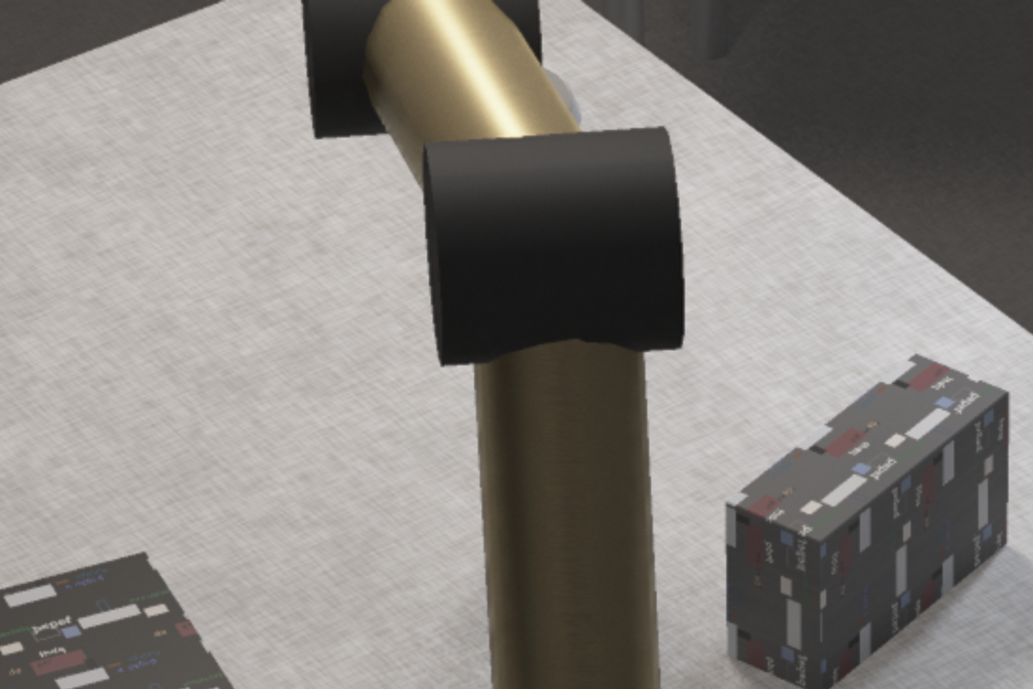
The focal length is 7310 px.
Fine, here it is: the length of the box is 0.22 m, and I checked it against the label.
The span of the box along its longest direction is 0.22 m.
